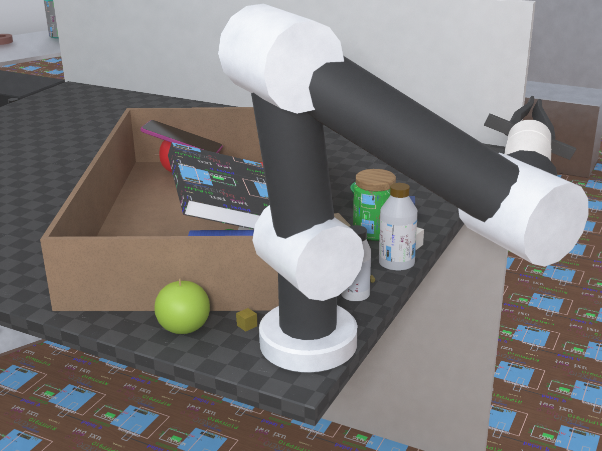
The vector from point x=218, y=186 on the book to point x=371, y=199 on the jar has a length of 26 centimeters.
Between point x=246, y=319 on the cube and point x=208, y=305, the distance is 6 centimeters.
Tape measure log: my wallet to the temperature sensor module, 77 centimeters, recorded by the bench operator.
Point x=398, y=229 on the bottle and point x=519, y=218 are 39 centimeters apart.
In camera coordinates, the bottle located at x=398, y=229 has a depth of 129 centimeters.
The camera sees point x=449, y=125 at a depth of 94 centimeters.
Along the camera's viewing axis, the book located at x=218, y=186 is 130 centimeters out.
